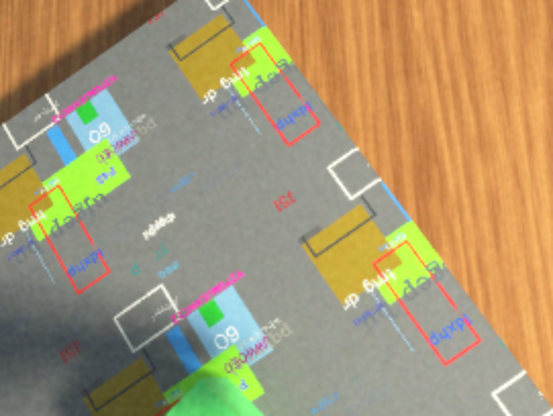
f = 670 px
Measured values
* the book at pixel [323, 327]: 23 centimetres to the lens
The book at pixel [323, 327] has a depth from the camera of 23 centimetres.
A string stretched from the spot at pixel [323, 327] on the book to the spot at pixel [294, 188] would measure 5.1 centimetres.
